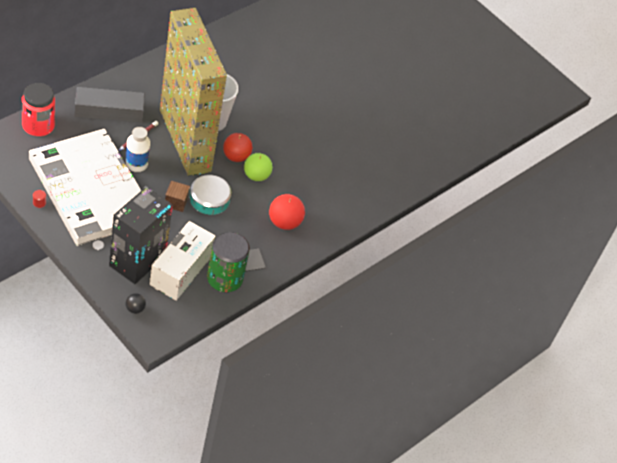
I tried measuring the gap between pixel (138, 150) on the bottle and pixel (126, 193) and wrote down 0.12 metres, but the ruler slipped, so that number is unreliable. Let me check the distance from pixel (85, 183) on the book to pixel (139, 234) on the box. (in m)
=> 0.29 metres.
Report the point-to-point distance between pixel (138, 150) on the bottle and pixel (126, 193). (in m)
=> 0.09 metres.
